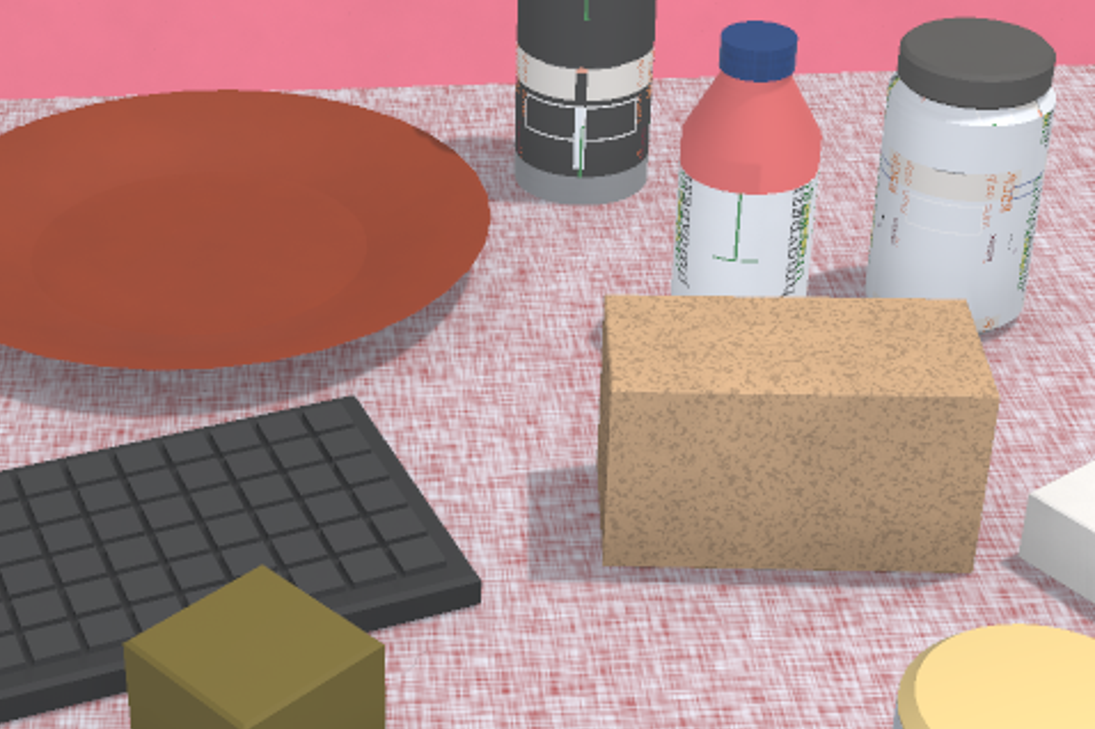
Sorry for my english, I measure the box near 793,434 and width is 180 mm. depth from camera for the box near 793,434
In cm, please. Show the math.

Physical span ≈ 18.0 cm (as stated)
Edges: (598, 431), (992, 436)
Apparent span = √((992 - 598)² + (436 - 431)²) = 394 px
Focal length ≈ 2210 px
Depth = focal length × physical span / apparent span = 2210 × 18.0 / 394 = 101.0 cm
